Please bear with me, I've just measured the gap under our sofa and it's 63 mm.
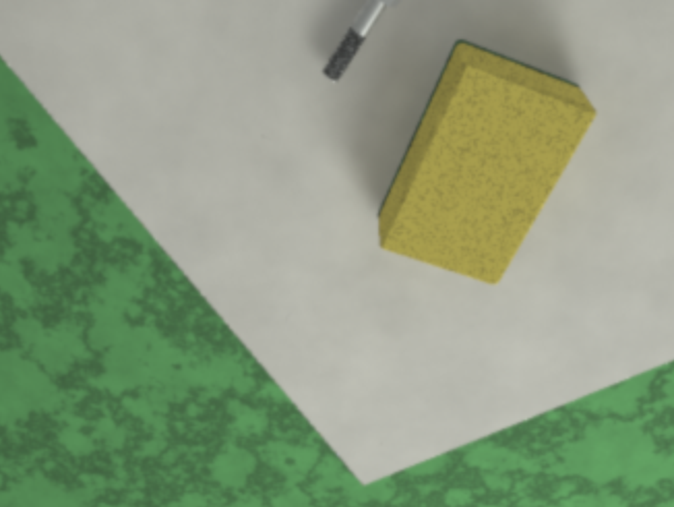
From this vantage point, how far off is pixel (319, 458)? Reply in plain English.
The depth of pixel (319, 458) is 1801 mm.
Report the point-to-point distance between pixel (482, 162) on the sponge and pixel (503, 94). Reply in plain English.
A string stretched from pixel (482, 162) on the sponge to pixel (503, 94) would measure 35 mm.
